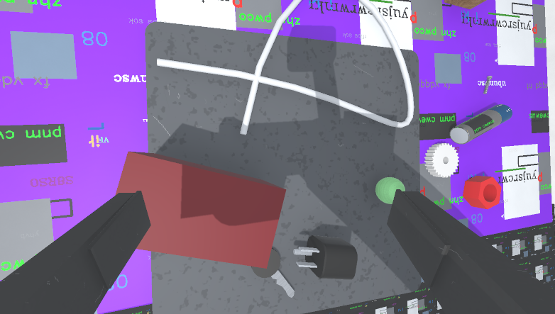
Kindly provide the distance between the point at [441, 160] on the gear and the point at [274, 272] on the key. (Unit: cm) 21.3
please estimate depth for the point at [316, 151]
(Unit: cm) 23.1
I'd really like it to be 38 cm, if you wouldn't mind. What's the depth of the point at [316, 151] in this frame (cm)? 23.1
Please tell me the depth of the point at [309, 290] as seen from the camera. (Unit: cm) 22.9
